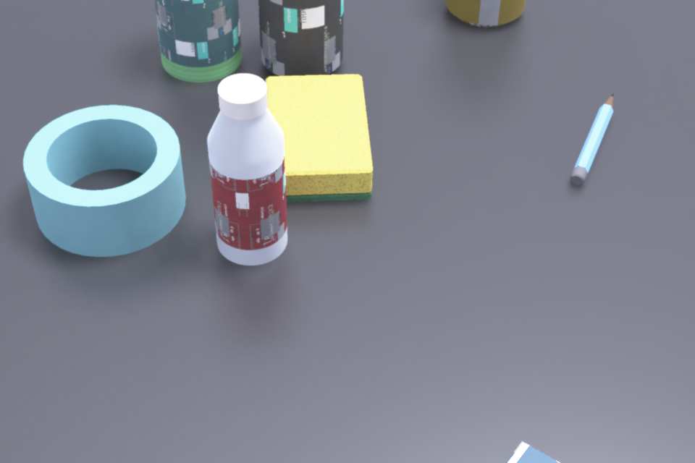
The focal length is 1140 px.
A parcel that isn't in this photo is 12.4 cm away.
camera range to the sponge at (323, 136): 83.2 cm
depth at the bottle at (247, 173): 72 cm
